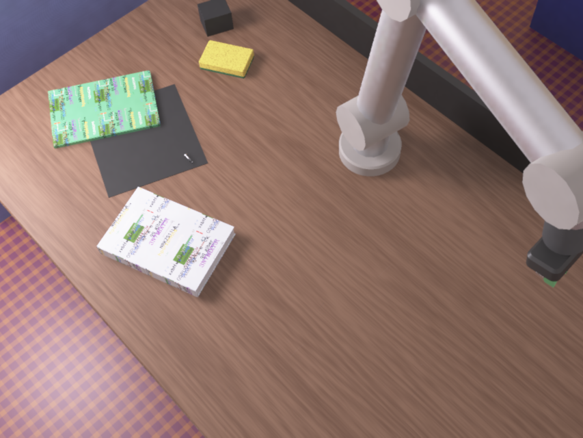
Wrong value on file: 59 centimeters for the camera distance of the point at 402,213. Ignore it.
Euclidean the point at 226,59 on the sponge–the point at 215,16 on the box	11.8 centimeters
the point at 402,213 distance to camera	158.6 centimeters
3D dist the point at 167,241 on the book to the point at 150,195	12.2 centimeters
